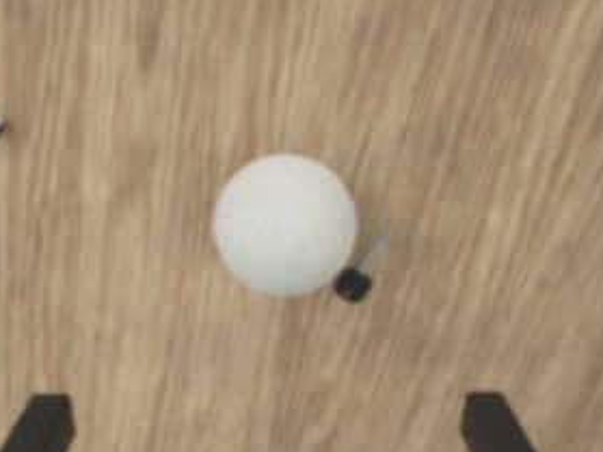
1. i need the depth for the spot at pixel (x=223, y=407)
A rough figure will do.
Its depth is about 34 centimetres.
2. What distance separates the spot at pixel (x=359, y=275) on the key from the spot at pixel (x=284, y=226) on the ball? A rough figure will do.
That's roughly 9 centimetres.
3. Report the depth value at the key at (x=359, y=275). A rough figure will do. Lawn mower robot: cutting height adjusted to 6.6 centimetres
Roughly 31 centimetres.
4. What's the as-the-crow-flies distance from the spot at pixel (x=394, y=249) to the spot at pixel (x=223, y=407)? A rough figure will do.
Somewhere around 14 centimetres.
